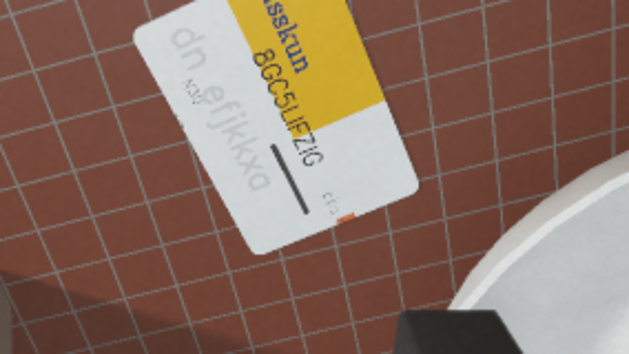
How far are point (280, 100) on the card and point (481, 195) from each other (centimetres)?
7.3 cm
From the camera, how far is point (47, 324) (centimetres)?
28.3 cm
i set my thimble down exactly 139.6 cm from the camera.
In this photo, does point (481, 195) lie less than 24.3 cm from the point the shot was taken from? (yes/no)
no
